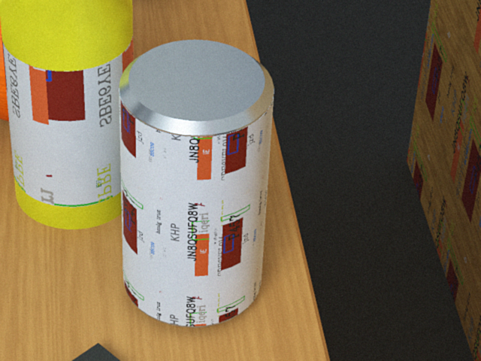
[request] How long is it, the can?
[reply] 0.132 meters
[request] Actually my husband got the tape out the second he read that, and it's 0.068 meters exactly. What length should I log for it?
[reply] 0.068 meters
